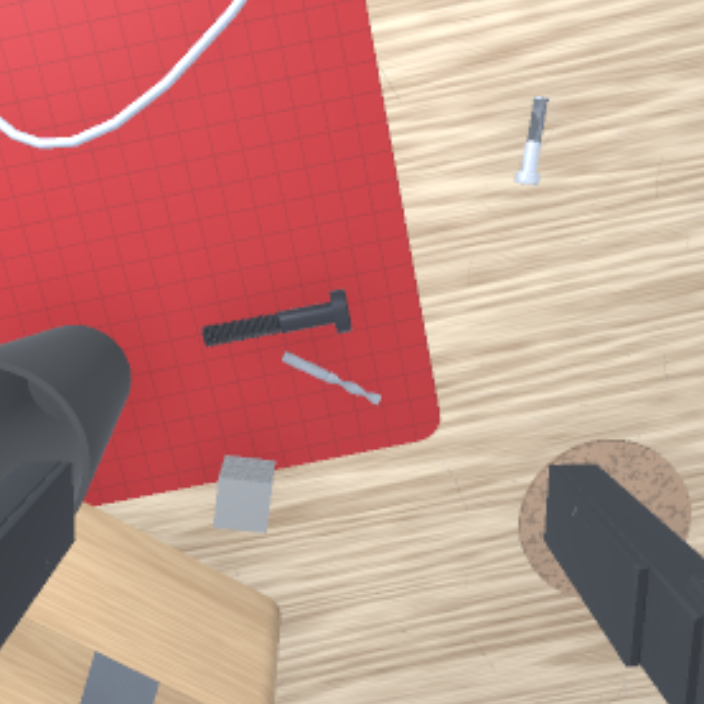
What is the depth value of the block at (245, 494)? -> about 36.3 cm
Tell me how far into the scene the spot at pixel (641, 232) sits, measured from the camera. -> about 36.7 cm
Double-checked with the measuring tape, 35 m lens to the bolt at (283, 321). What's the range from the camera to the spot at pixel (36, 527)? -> about 13 cm
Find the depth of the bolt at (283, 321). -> About 35 cm, going by the photo. Is 35 m a typo?
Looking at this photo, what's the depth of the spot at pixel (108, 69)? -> about 32.8 cm
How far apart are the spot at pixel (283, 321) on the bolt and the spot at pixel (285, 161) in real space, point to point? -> about 8.3 cm
